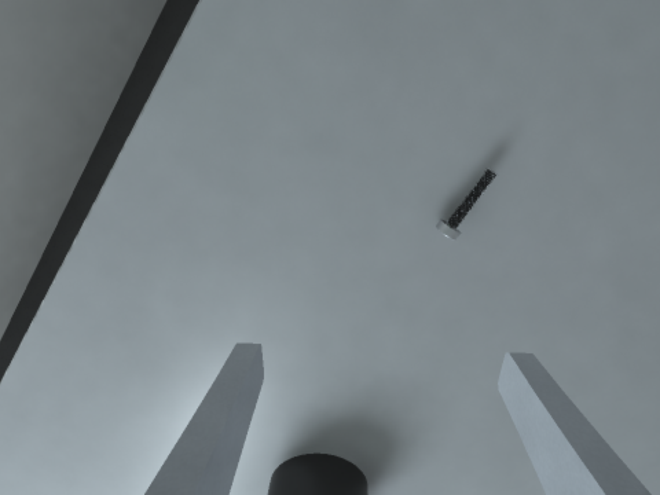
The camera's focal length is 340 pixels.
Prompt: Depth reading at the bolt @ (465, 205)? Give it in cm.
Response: 20.3 cm.

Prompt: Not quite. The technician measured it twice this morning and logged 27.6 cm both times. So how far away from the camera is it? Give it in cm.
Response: 27.6 cm.

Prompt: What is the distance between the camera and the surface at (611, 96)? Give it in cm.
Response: 25.2 cm.

